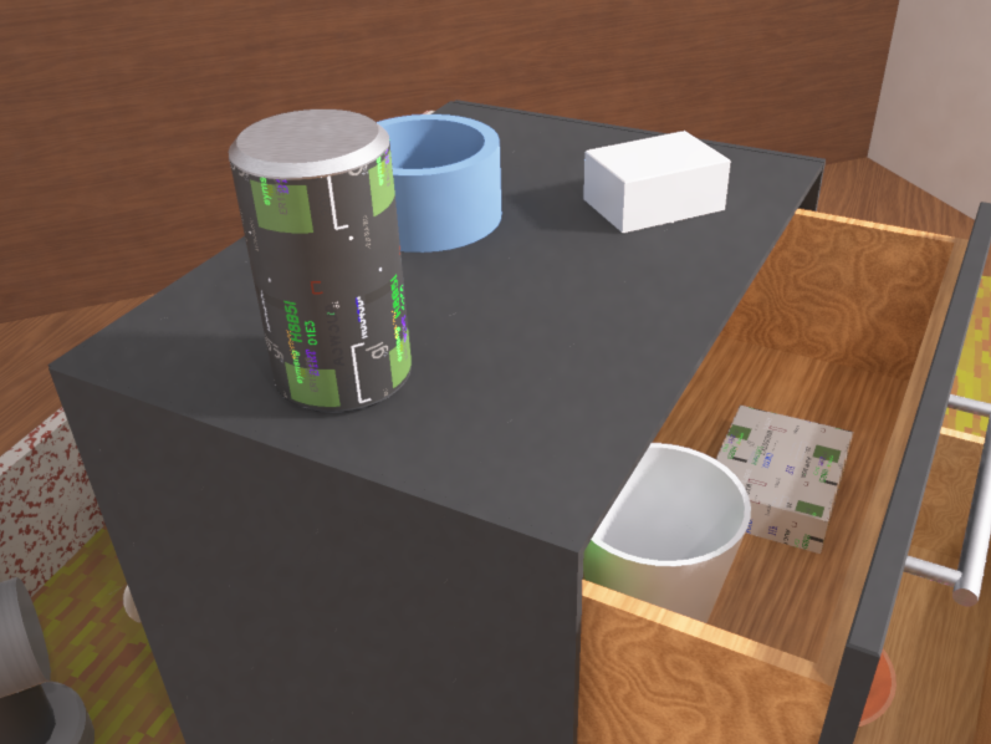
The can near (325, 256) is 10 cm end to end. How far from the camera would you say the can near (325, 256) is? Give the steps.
Actual size = 10.0 cm (from the question)
Endpoints: (301, 111), (361, 409)
Size in the image = √((361 - 301)² + (409 - 111)²) = 304 px
Focal length ≈ 980 px
Depth = focal length × actual size / size in the image = 980 × 10.0 / 304 = 32.2 cm
